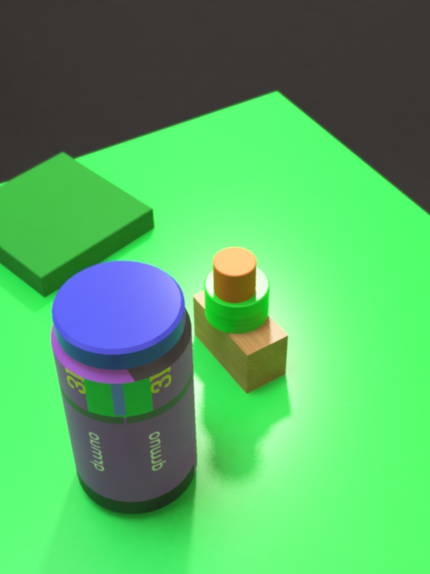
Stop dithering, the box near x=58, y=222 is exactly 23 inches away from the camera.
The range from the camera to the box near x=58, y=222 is 23 inches.
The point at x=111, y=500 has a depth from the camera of 17.1 inches.
